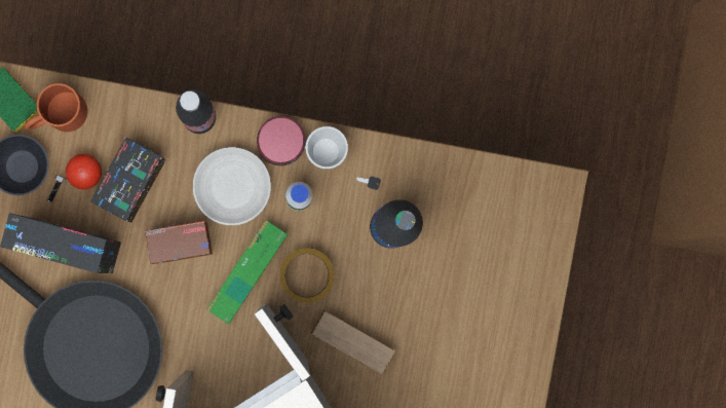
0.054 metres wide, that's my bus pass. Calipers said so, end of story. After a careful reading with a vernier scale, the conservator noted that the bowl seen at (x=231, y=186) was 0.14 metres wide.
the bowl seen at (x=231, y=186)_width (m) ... 0.14
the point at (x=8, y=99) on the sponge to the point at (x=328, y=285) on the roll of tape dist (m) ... 0.68
